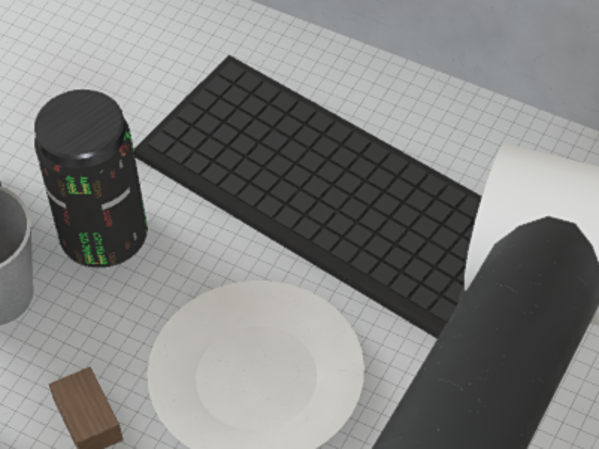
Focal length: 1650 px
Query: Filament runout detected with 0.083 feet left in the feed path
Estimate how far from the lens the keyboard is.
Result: Approx. 4.4 feet.
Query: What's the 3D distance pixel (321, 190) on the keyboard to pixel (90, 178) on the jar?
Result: Approx. 0.7 feet.
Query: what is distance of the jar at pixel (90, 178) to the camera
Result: Approx. 4 feet.
